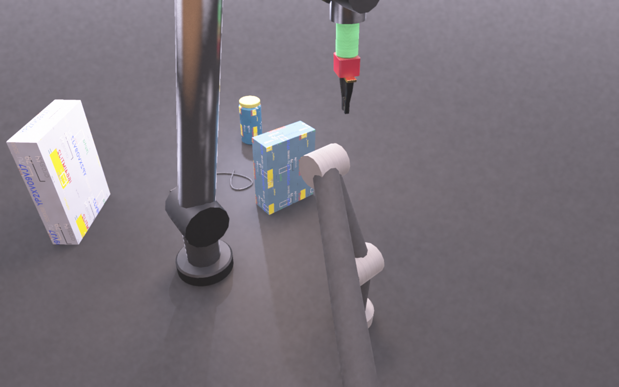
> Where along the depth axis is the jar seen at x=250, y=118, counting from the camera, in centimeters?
around 135.7 cm
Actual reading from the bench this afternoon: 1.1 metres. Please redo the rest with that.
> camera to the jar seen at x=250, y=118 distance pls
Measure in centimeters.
110 cm
